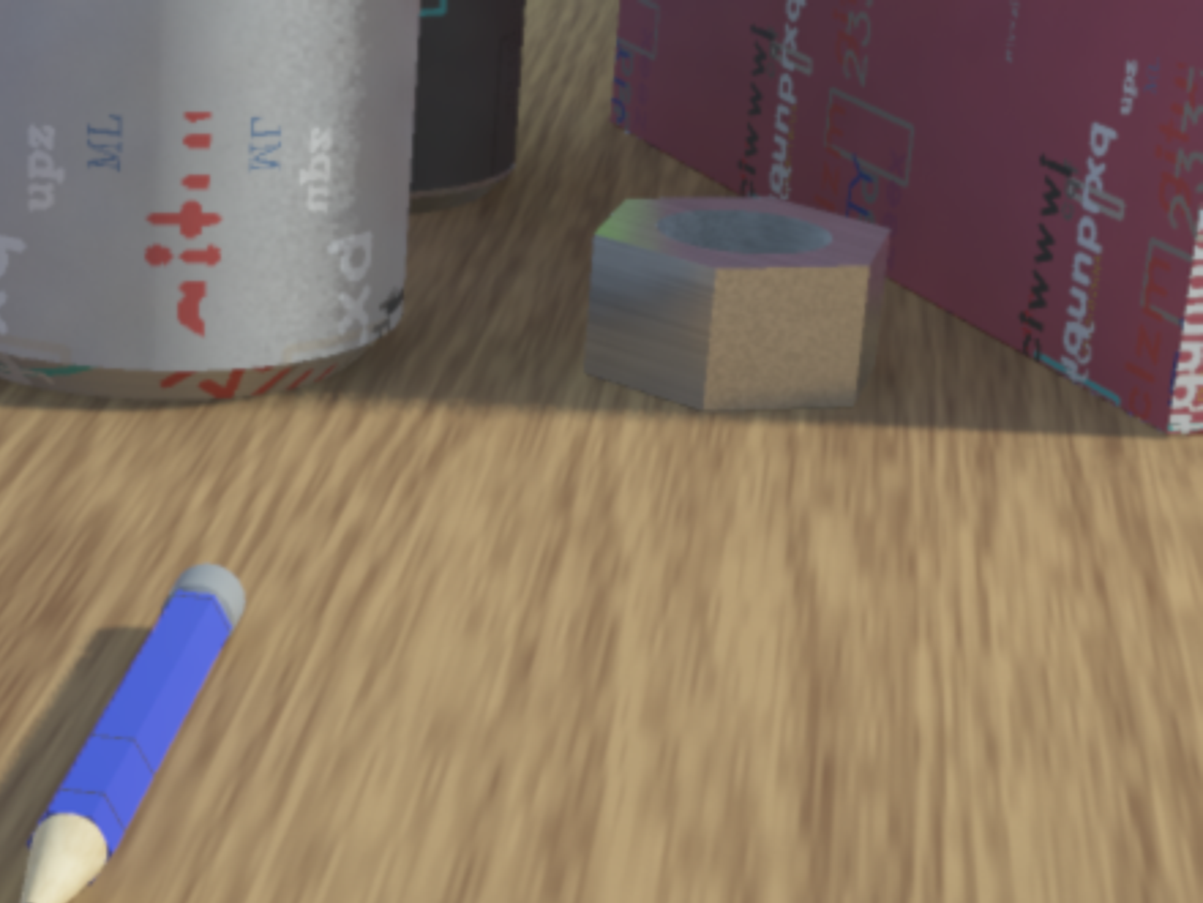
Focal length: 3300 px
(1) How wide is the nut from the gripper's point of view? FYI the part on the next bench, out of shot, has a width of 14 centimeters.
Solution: about 4.1 centimeters
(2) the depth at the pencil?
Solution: about 31.9 centimeters
